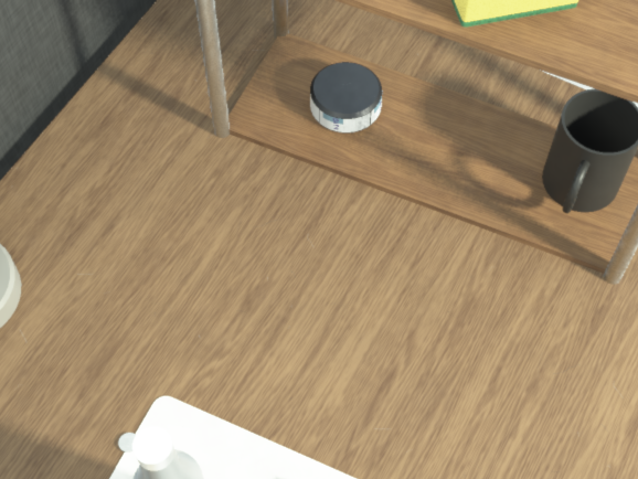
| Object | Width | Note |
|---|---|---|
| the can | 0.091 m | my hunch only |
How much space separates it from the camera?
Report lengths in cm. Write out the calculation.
True size ≈ 8.2 cm
Edge pixels: (310, 97), (381, 97)
Size in pixels = 381 − 310 = 71 px
Focal length ≈ 1040 px
Distance = focal length × true size ÷ size in pixels = 1040 × 8.2 ÷ 71 = 120.1 cm
